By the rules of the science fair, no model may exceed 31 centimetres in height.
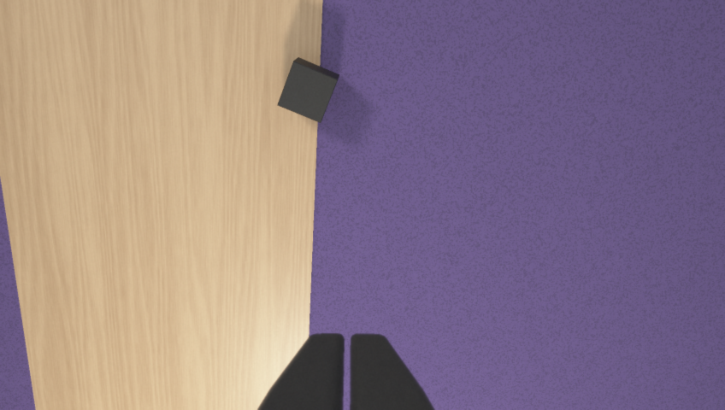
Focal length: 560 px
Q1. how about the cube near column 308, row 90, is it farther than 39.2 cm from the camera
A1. no

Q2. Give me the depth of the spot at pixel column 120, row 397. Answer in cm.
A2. 44.4 cm, roughly.

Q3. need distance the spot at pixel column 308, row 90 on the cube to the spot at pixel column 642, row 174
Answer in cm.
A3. Somewhere around 23.5 cm.

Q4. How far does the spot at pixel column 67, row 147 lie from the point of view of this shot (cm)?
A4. It's roughly 37.7 cm from the lens.

